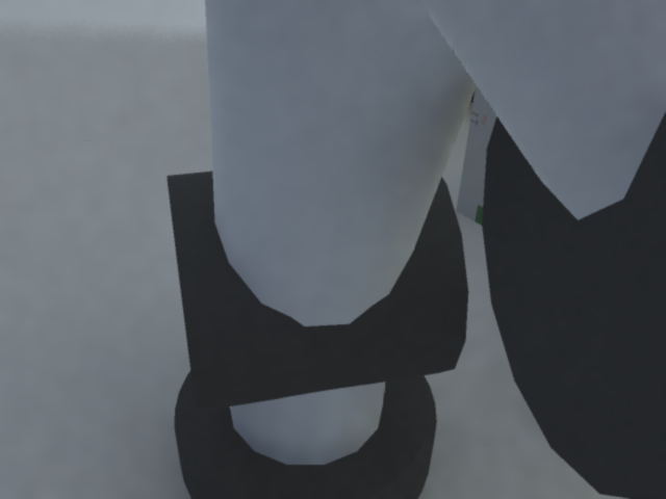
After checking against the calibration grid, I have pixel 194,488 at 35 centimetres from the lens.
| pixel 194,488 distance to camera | 35 centimetres |
